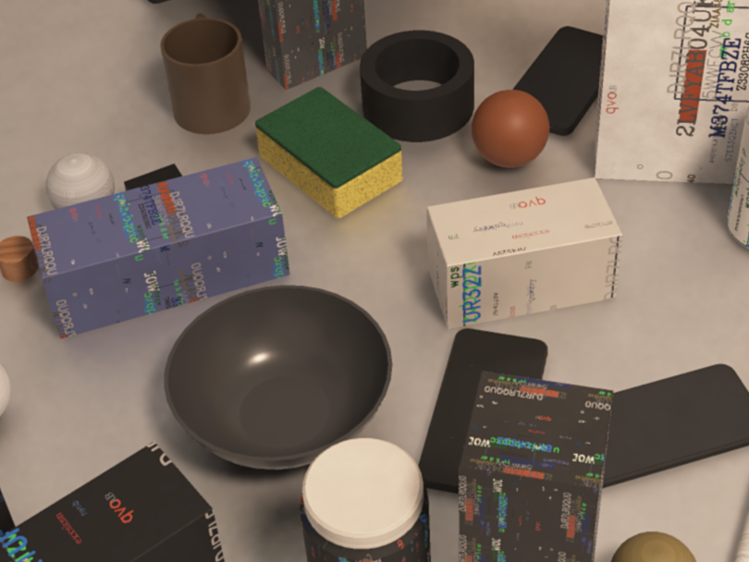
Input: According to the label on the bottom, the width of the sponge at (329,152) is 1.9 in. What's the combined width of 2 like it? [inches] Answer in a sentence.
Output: That comes to 3.8 in.
